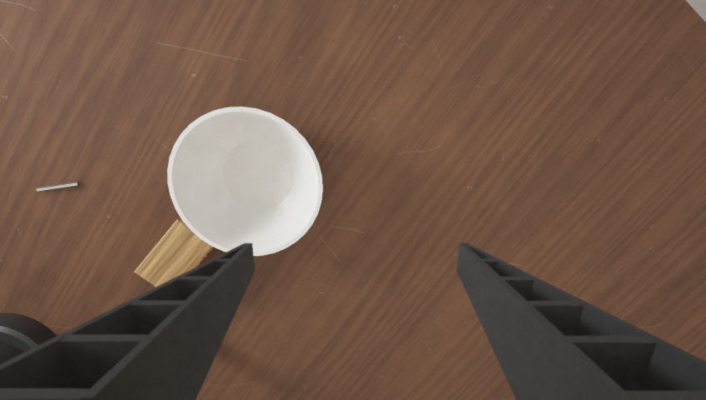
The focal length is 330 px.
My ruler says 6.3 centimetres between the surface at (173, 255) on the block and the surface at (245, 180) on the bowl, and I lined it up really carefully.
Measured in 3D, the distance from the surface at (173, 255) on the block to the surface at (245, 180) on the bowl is 6.3 centimetres.
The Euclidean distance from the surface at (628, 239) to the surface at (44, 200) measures 40.3 centimetres.
